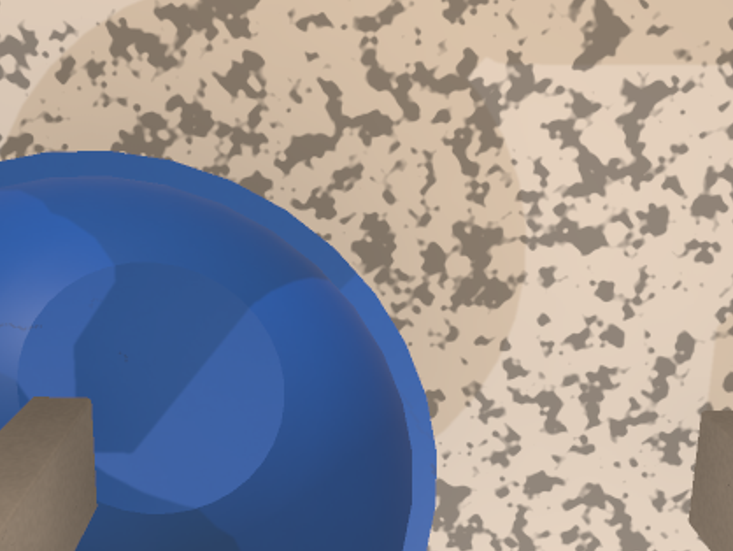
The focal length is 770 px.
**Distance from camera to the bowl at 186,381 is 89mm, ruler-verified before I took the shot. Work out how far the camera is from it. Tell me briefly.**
The range from the camera to the bowl at 186,381 is 89mm.

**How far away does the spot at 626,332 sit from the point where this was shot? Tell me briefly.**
The spot at 626,332 has a depth from the camera of 93mm.

